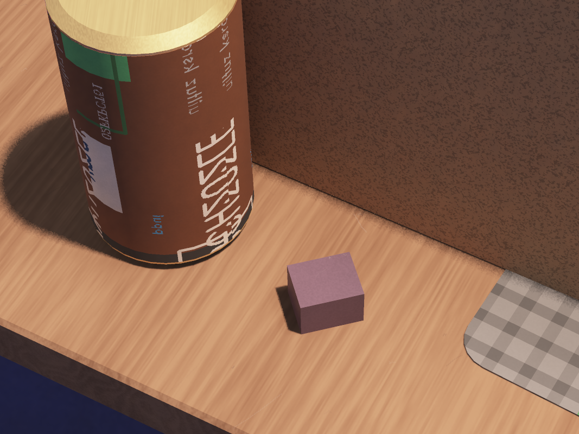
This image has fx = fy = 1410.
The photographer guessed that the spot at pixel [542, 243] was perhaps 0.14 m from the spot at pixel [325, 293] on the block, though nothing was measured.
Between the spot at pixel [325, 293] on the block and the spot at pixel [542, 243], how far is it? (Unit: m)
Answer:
0.082
